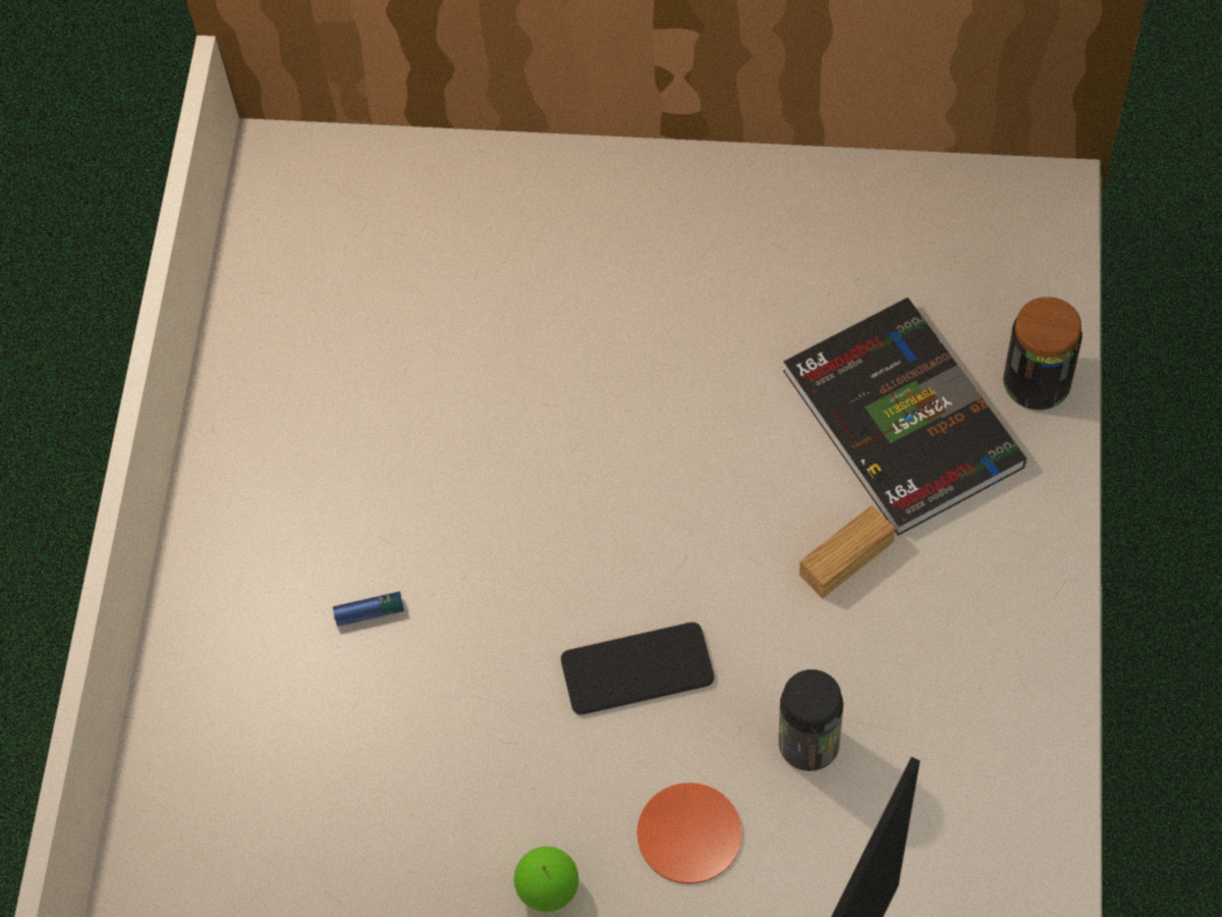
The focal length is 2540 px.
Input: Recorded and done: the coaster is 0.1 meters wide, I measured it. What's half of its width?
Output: 0.05 meters.
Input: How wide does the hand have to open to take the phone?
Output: 0.07 meters.
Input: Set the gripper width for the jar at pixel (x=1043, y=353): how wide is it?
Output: 0.07 meters.
